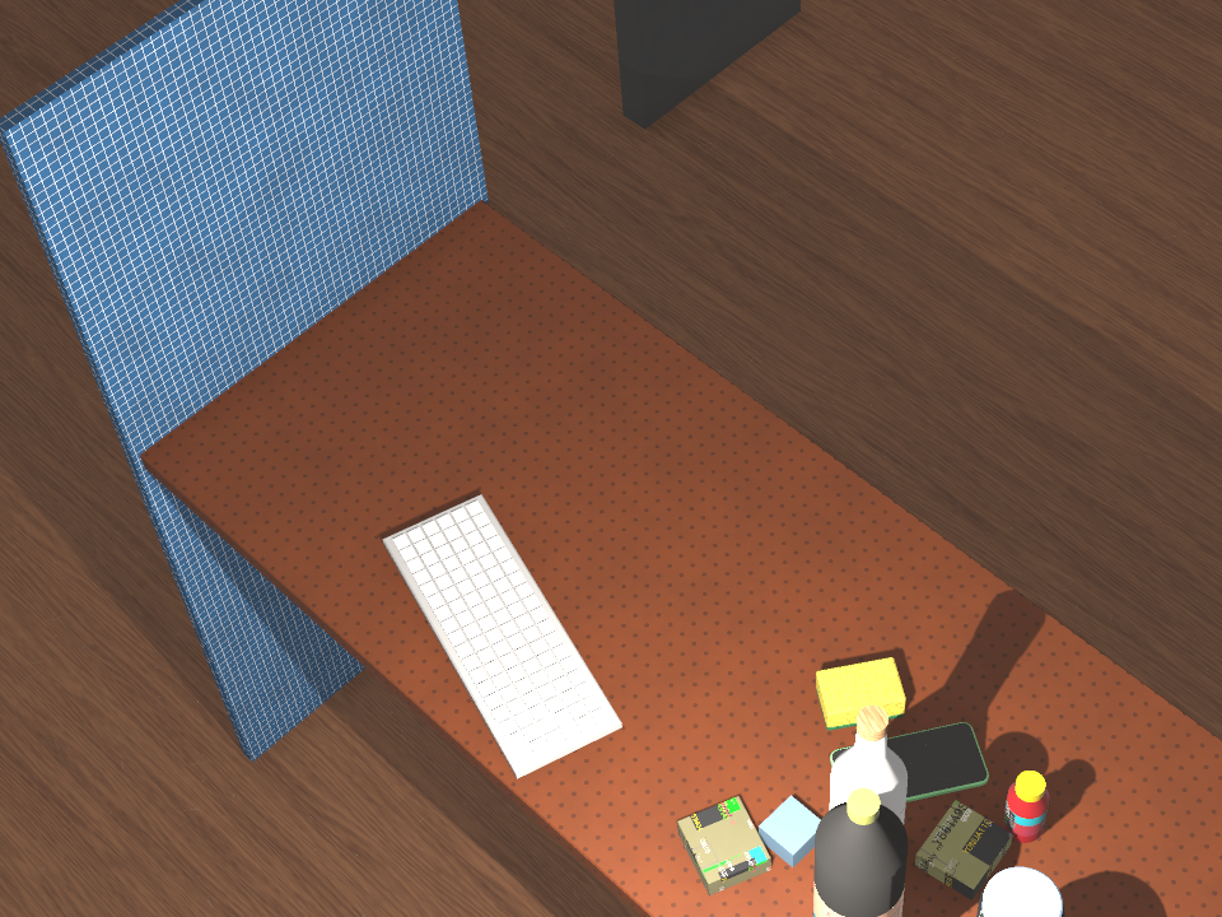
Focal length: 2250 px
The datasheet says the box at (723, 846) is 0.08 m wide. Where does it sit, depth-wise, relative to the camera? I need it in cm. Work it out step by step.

Real size = 8.0 cm, as given
Edge pixels: (693, 860), (756, 829)
Size in pixels = √((756 - 693)² + (860 - 829)²) = 70 px
Distance = focal length × real size / size in pixels = 2250 × 8.0 / 70 = 257.1 cm
